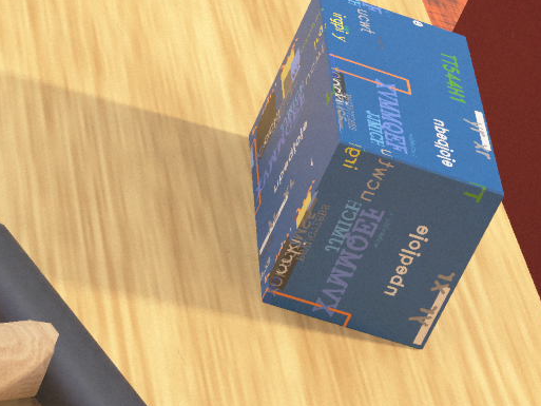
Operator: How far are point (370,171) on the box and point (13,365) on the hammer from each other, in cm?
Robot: 16.5 cm.
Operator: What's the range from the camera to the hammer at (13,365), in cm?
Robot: 76.4 cm.
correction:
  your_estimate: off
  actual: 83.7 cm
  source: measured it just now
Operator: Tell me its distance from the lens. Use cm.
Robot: 83.7 cm.
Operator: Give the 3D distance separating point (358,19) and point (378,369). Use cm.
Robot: 16 cm.
